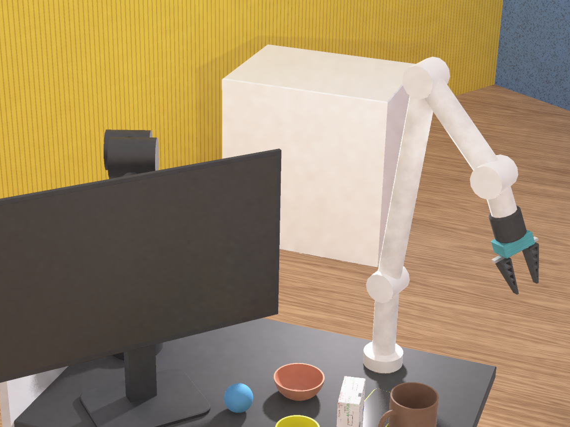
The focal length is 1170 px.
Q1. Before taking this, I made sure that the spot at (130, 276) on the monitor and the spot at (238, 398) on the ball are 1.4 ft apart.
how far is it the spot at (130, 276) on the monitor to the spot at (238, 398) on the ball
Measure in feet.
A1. 1.4 ft

